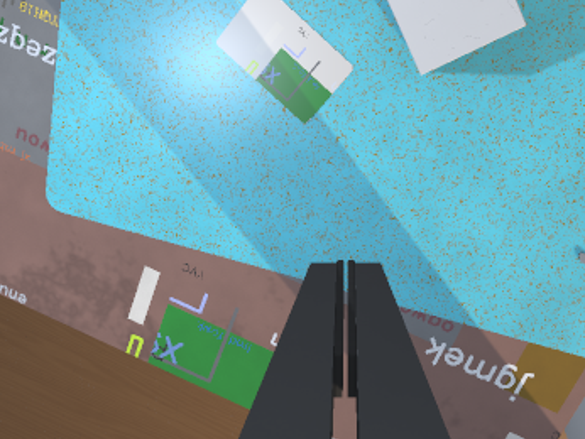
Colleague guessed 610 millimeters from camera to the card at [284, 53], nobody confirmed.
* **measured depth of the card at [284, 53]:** 370 millimeters.
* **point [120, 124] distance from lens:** 420 millimeters.
